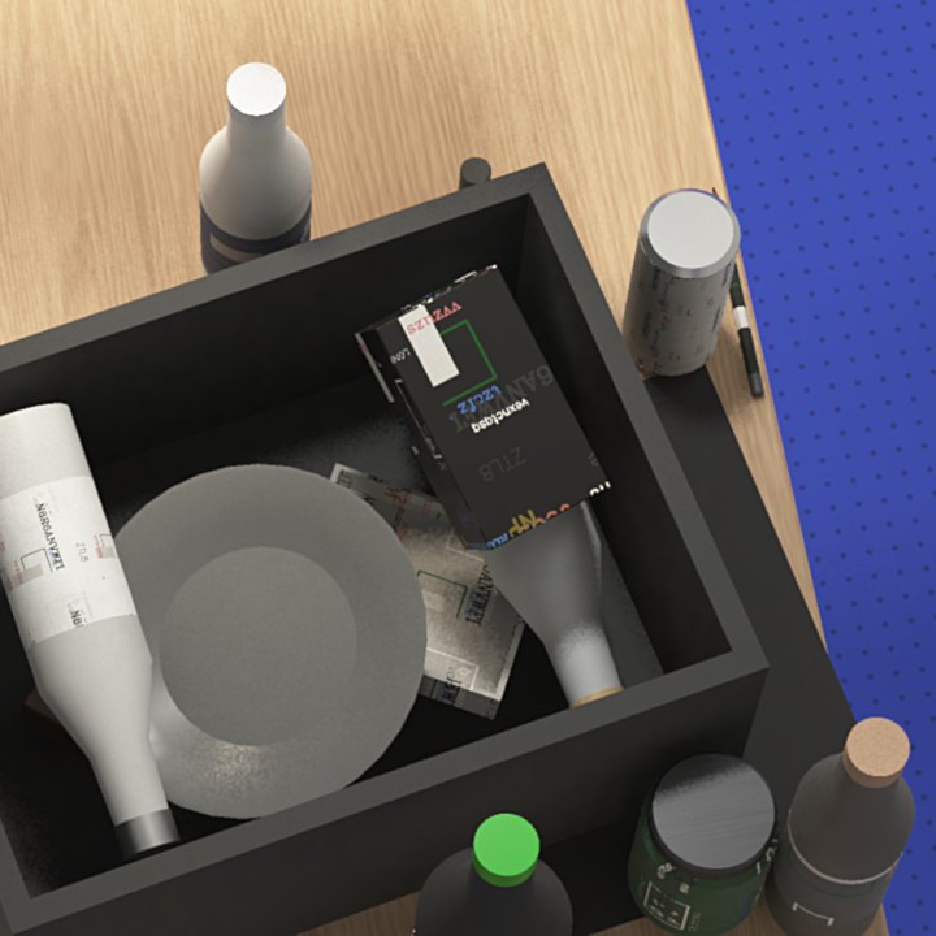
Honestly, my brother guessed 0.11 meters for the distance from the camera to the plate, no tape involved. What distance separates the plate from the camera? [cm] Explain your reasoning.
Real size ≈ 14.8 cm
Edge pixels: (152, 658), (426, 609)
Size in the image = √((426 - 152)² + (658 - 609)²) = 278 px
Focal length ≈ 4630 px
Depth = focal length × real size / size in the image = 4630 × 14.8 / 278 = 246.5 cm
